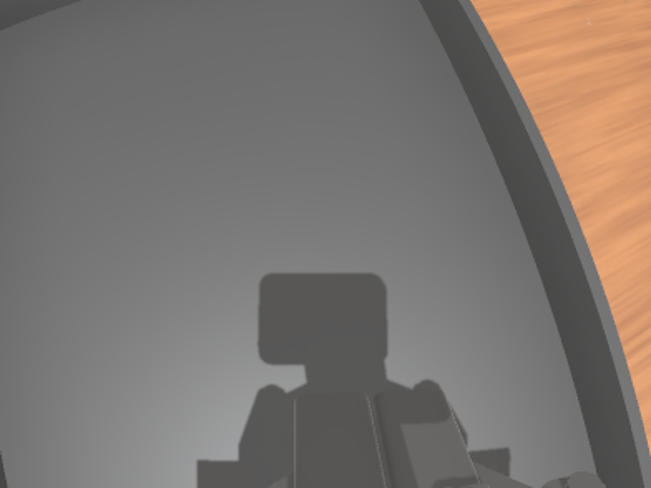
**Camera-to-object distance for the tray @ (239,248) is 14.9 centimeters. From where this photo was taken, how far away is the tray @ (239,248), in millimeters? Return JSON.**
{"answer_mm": 149}

